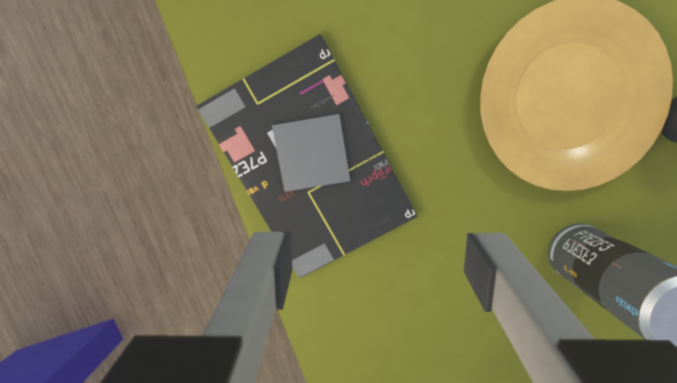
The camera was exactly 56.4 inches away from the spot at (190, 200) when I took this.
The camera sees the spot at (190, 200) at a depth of 56.4 inches.
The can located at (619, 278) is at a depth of 12.6 inches.
